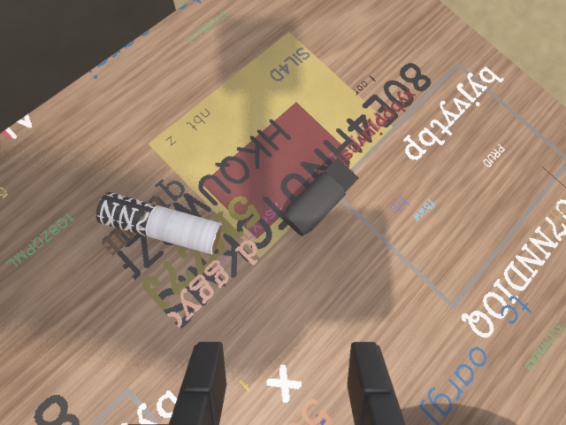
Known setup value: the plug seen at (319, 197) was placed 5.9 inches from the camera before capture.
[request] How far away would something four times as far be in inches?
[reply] 23.6 inches
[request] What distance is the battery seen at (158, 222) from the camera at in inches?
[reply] 5.4 inches
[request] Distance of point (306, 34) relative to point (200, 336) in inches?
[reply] 6.3 inches
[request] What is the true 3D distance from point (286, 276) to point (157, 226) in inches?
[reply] 2.3 inches
